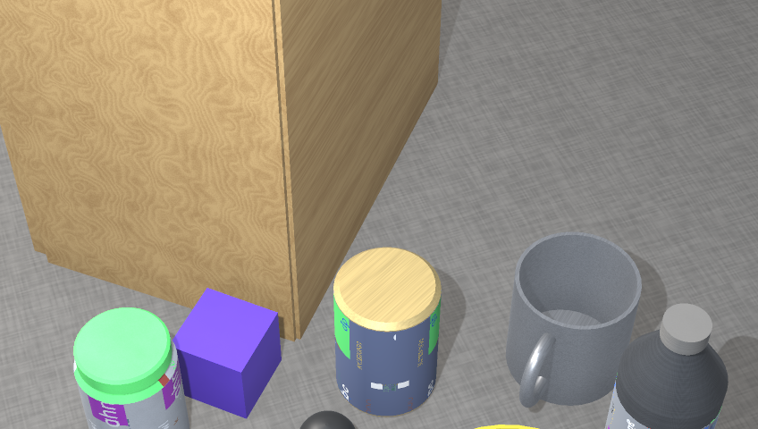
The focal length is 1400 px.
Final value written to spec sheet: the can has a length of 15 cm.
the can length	15 cm
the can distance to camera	112 cm
